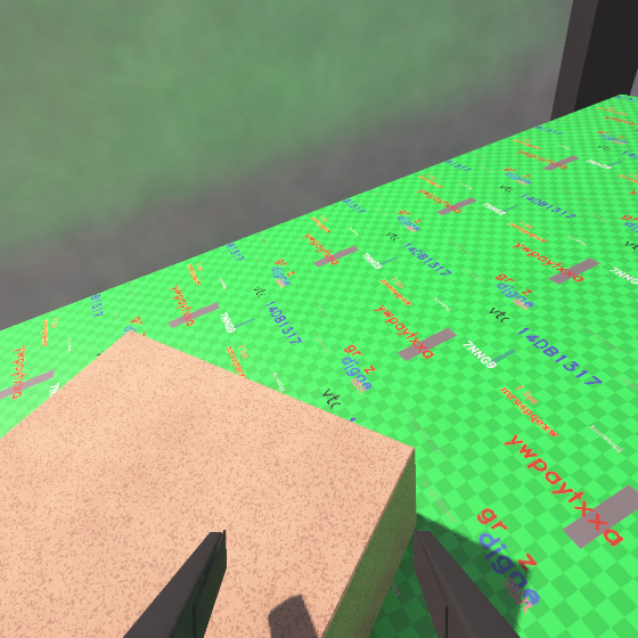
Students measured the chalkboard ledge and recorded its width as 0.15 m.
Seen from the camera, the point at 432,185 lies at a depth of 0.583 m.
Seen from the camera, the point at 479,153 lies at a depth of 0.633 m.
